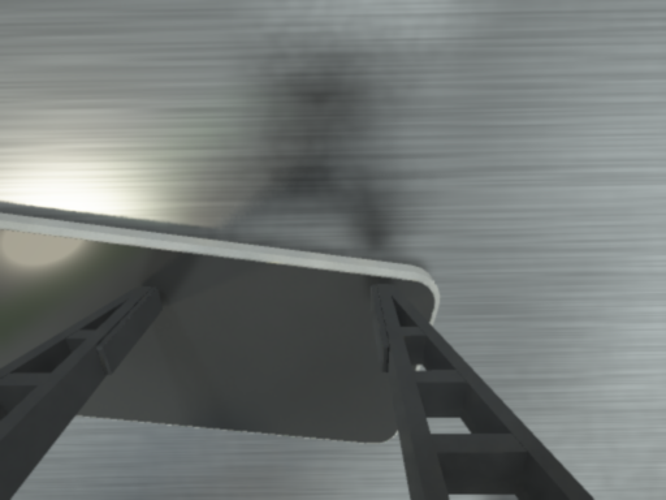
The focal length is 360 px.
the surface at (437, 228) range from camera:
11.3 centimeters.
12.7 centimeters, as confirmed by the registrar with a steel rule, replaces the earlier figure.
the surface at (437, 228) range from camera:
12.7 centimeters.
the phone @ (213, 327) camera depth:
13.2 centimeters.
